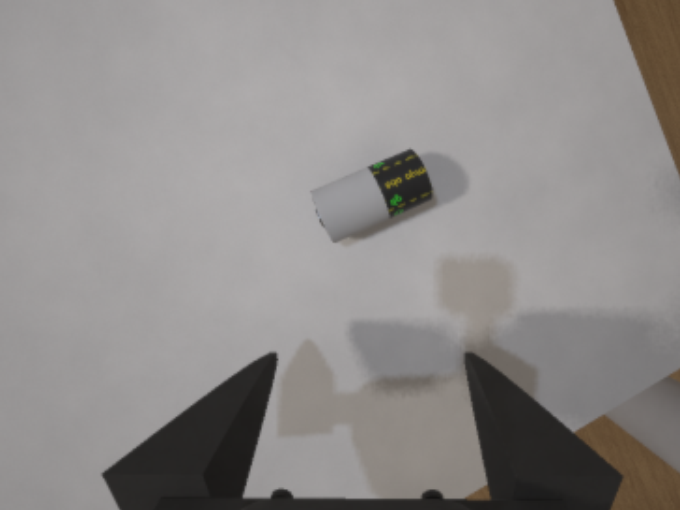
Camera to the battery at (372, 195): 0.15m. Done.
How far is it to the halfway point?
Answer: 0.075m
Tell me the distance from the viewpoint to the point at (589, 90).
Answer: 0.169m
